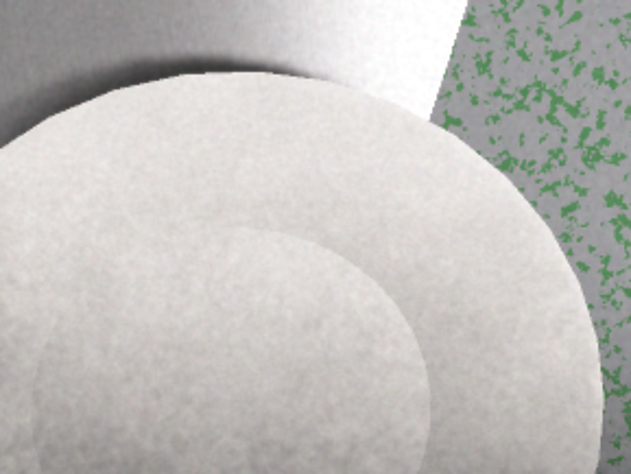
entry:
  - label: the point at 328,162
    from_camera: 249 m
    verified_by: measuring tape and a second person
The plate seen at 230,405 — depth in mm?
About 272 mm
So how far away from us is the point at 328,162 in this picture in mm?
Roughly 249 mm. The 249 m figure must have the wrong number or unit.
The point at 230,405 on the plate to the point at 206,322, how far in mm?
About 24 mm
